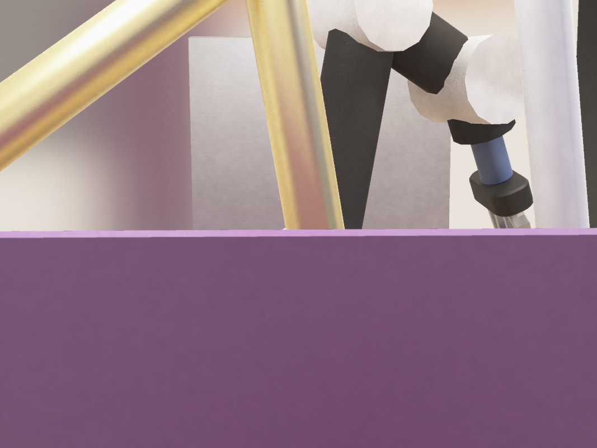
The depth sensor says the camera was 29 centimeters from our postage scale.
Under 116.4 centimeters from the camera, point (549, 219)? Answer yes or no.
Yes.
